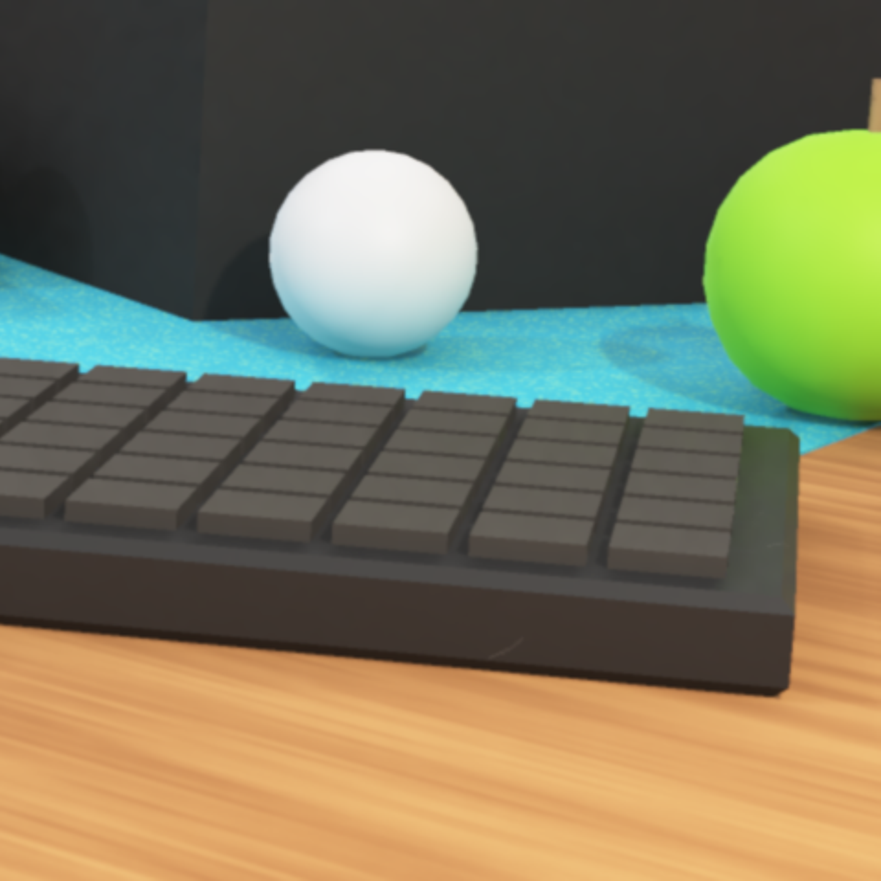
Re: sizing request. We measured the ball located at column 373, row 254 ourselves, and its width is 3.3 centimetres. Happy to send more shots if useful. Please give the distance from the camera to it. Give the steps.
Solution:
Real span = 3.3 cm (given)
Endpoints: (294, 191), (452, 317)
Span in the image = √((452 - 294)² + (317 - 191)²) = 202 px
Focal length ≈ 3350 px
Distance from the camera = focal length · real span / span in the image = 3350 · 3.3 / 202 = 54.7 cm
